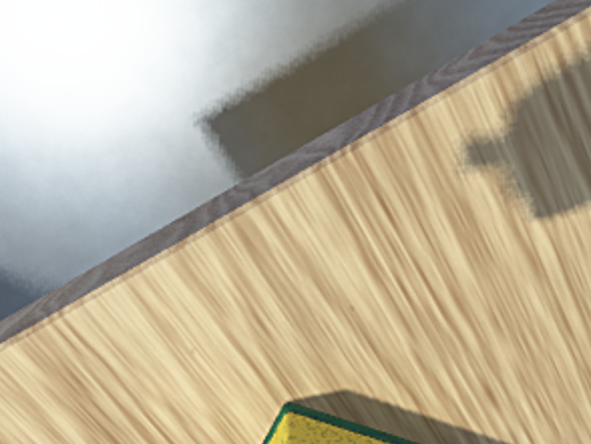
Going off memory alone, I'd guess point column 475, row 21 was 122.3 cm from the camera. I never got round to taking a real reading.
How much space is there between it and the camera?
108.5 cm
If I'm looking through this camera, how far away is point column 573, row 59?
22.5 cm
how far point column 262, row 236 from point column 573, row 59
12 cm
